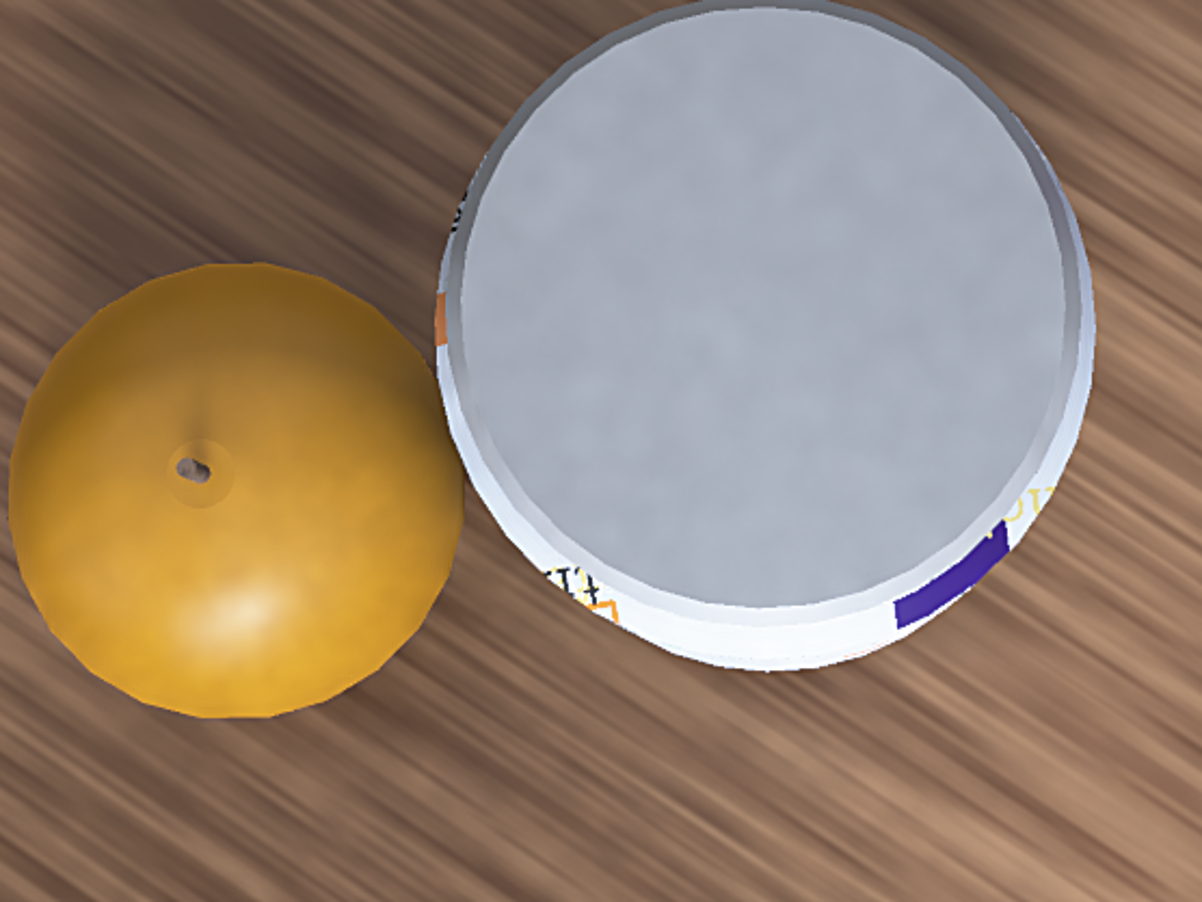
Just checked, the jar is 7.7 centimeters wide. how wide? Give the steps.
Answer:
Physical size = 7.7 cm (given)
Answer: 7.7 cm
